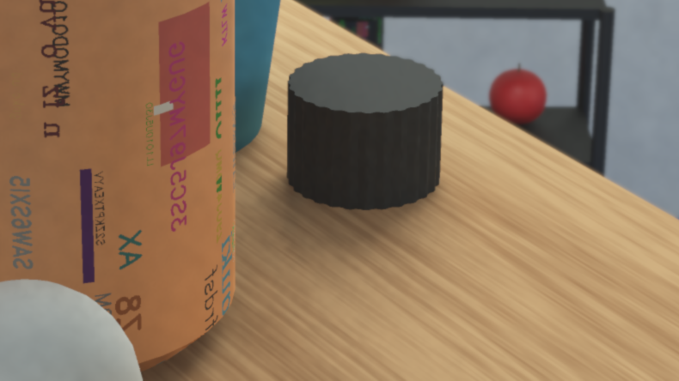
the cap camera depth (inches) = 21.6
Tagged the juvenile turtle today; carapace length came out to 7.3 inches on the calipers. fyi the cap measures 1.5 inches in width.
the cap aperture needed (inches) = 1.5
